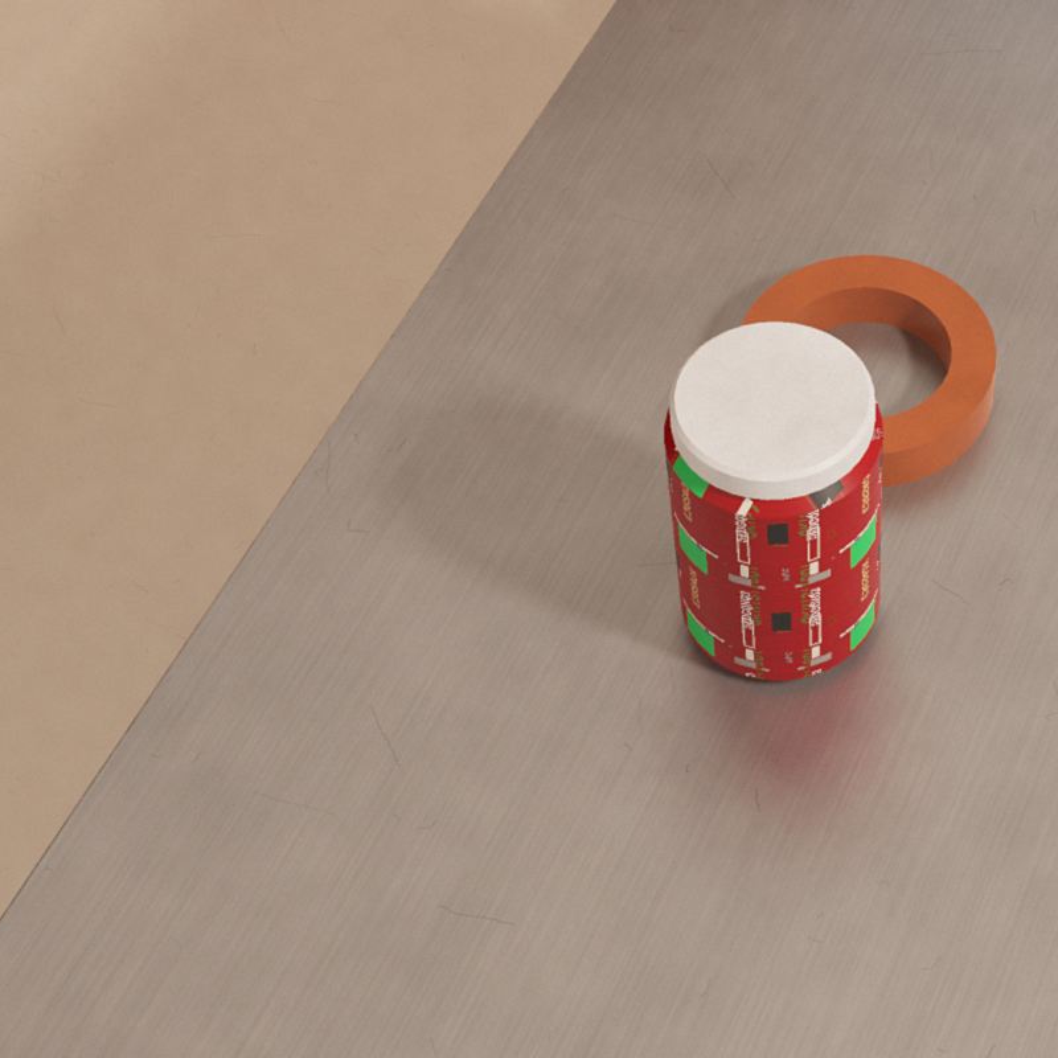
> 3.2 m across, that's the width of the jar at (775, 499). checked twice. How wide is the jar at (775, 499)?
That 3.2 m doesn't fit this picture. I'd estimate 3.2 in.
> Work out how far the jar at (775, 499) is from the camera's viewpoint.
33.8 in
